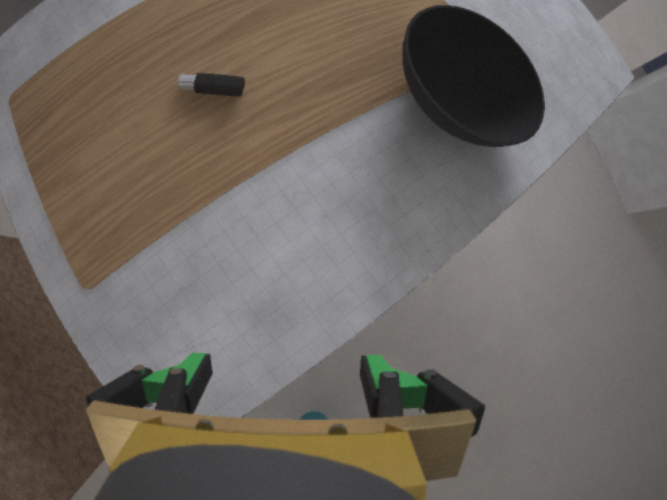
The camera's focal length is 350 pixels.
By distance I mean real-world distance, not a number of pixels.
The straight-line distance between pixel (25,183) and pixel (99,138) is 0.087 m.
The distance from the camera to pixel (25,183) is 0.222 m.
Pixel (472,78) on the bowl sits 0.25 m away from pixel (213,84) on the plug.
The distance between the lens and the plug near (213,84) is 0.25 m.
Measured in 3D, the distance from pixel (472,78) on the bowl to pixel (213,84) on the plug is 0.25 m.
